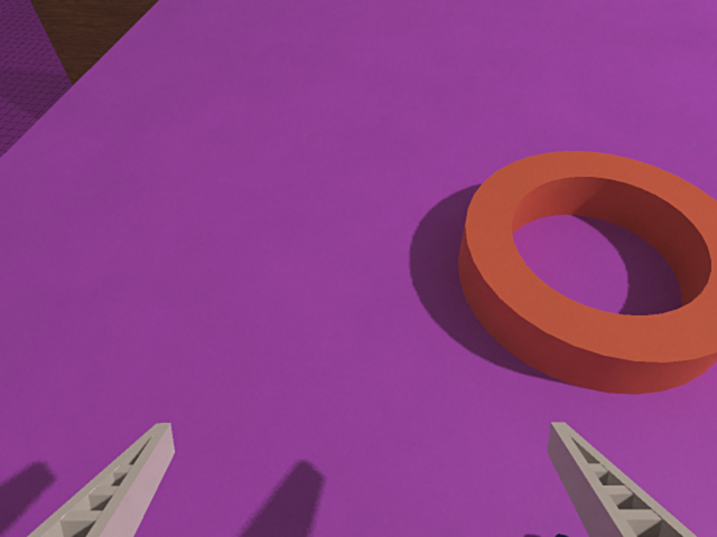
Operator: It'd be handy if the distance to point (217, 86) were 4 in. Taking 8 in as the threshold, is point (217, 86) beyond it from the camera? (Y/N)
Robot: Y.
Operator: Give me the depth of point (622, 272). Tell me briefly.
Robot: Around 8.7 in.
